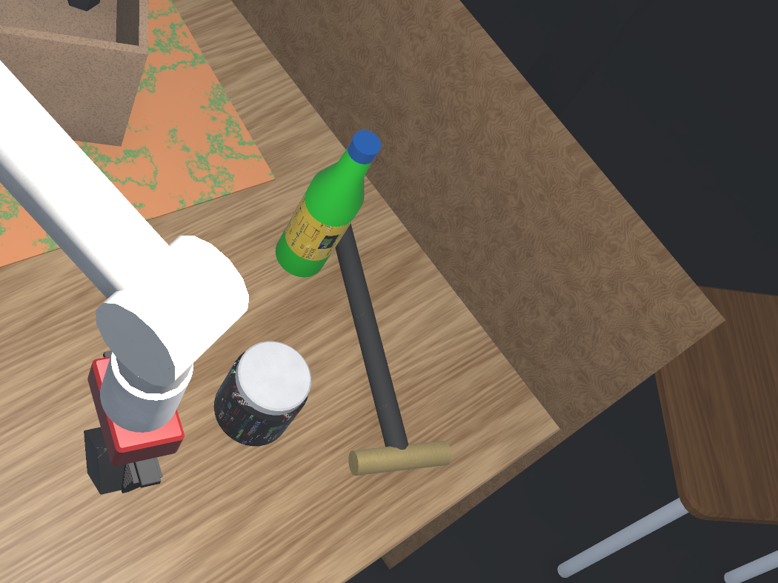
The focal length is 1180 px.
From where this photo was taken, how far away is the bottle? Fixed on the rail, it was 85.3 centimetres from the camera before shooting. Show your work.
Distance ≈ 85.3 cm (given)
Answer: 85.3 cm
